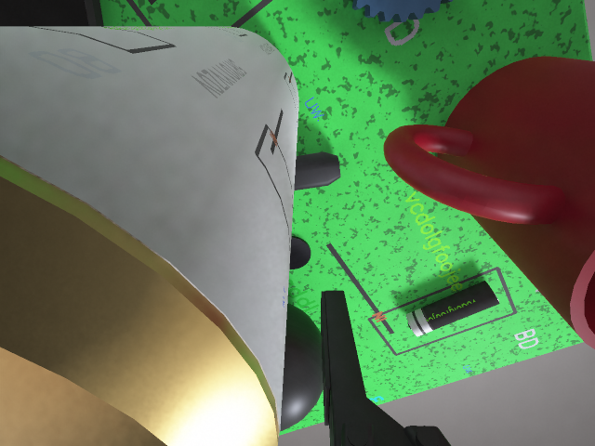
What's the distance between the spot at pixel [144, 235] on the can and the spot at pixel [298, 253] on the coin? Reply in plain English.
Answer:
Around 16 centimeters.
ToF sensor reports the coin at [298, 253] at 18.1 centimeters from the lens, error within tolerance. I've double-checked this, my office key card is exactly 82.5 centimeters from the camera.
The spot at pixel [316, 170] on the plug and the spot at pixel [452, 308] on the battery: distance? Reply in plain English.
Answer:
I get 12.1 centimeters.
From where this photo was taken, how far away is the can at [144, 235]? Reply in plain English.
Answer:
The camera is 1.7 centimeters from the can at [144, 235].
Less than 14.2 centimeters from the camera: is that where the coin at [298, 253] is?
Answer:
no
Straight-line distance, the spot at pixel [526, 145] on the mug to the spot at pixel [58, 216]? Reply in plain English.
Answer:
11.6 centimeters
